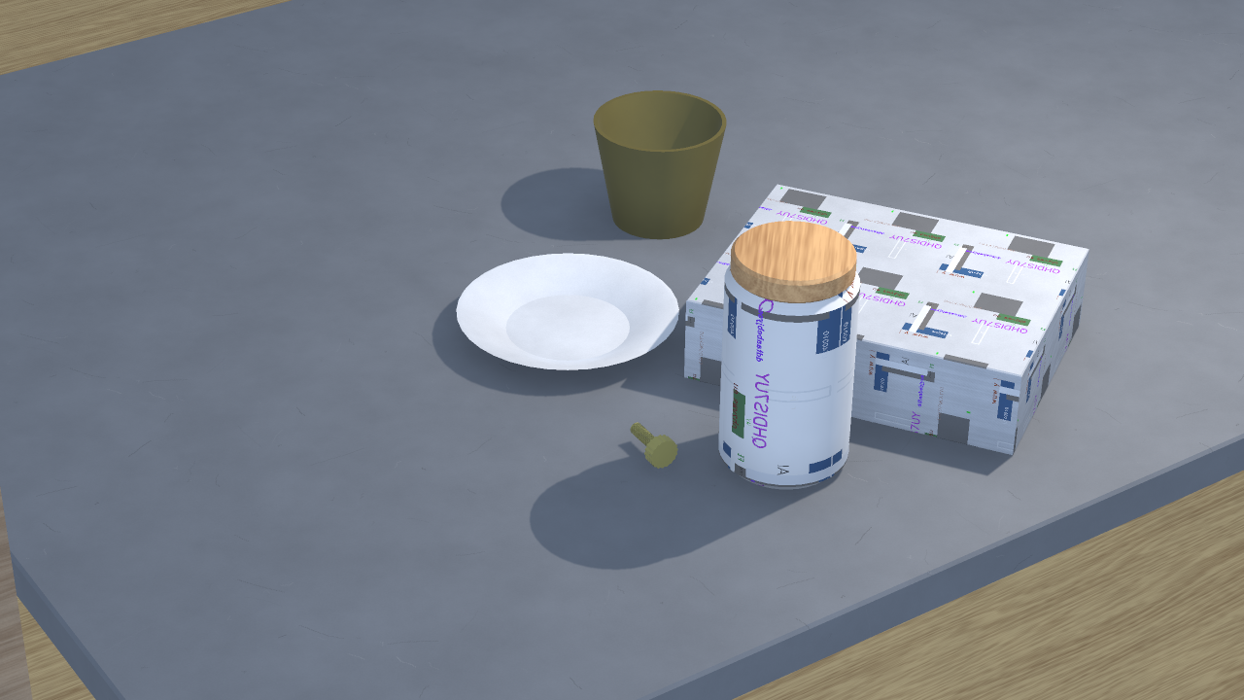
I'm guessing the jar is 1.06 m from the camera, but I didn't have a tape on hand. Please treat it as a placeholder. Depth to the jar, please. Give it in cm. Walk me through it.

Physical size ≈ 15.8 cm
Endpoints: (784, 488), (794, 221)
Size in pixels = sqrt((794 - 784)^2 + (488 - 221)^2) = 267 px
Focal length ≈ 2510 px
Distance from the camera = focal length * physical size / size in pixels = 2510 * 15.8 / 267 = 148.5 cm
